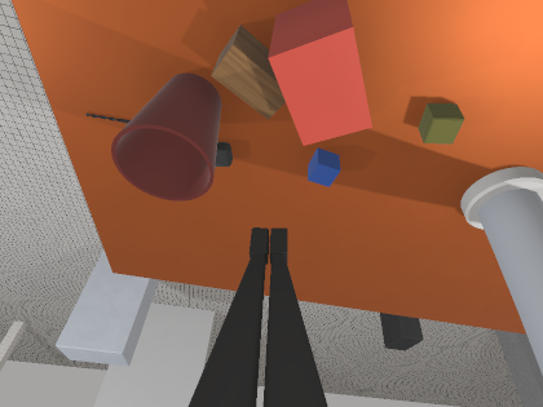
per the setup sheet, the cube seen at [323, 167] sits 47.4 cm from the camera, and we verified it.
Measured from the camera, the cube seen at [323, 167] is 47.4 cm away.
